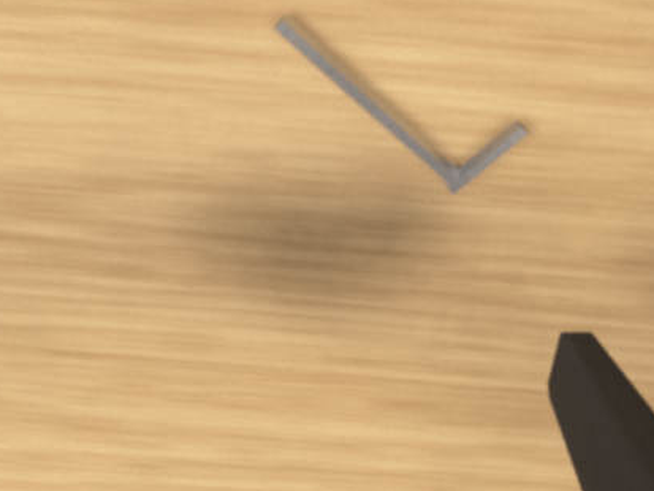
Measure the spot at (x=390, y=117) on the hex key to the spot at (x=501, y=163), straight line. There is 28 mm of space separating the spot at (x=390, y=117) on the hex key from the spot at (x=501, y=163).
28 mm

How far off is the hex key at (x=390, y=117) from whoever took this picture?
about 130 mm

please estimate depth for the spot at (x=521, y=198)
about 144 mm

